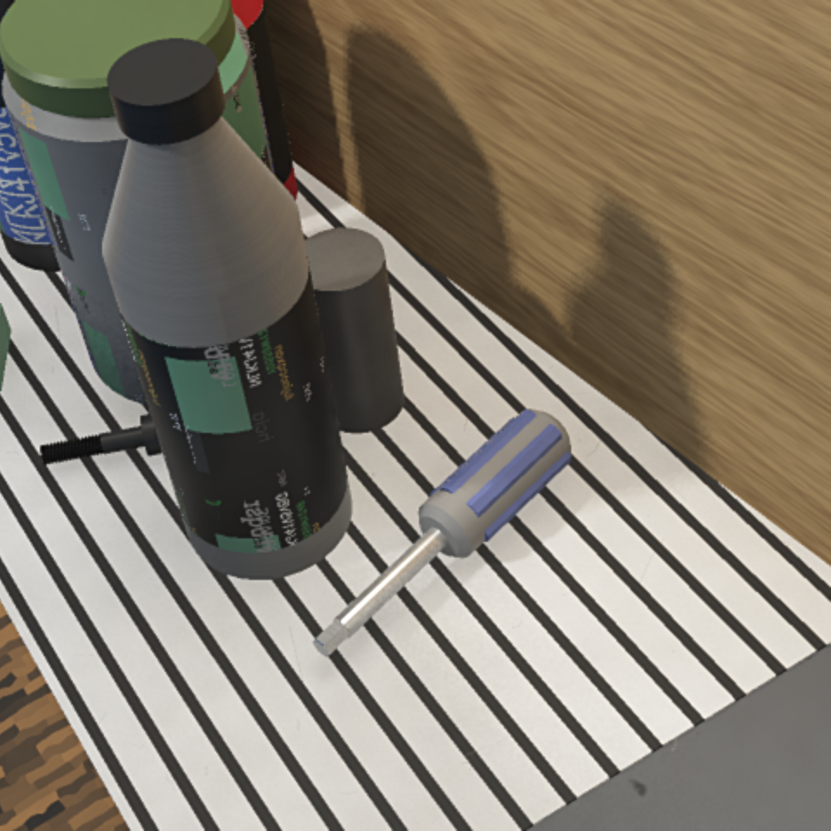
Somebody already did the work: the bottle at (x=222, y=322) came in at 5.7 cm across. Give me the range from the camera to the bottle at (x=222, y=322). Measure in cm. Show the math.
Real size = 5.7 cm, as given
Edges: (126, 336), (310, 281)
Size in the image = √((310 - 126)² + (336 - 281)²) = 192 px
Focal length ≈ 1640 px
Depth = focal length · real size / size in the image = 1640 · 5.7 / 192 = 48.7 cm
